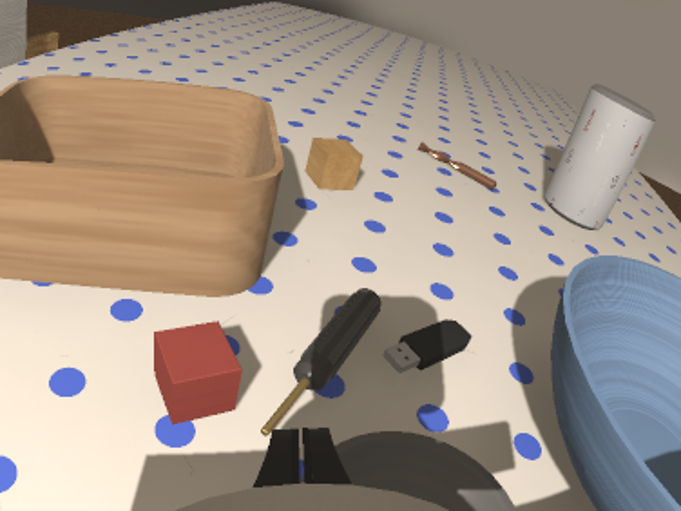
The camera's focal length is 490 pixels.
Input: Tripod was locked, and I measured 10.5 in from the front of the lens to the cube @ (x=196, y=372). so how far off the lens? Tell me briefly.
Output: Using the given value, 10.5 in.
